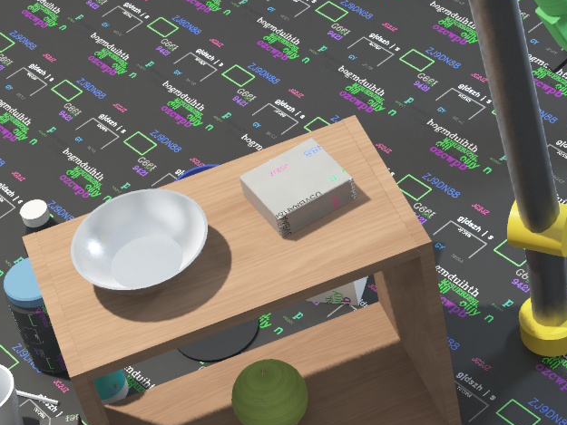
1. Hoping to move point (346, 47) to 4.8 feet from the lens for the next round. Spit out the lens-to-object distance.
about 7.4 feet
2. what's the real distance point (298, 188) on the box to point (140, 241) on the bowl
about 0.5 feet
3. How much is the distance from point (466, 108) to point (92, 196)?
about 1.6 feet
